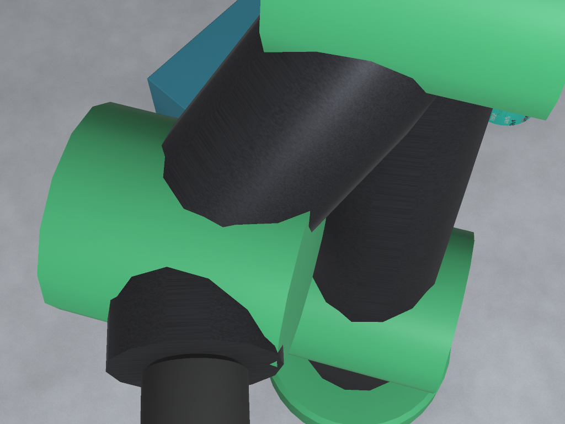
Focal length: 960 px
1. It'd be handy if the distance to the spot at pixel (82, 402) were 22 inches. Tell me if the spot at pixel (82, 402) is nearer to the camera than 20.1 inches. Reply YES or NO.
NO
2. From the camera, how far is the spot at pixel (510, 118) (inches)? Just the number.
32.8
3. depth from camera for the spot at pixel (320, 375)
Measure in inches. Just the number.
28.3
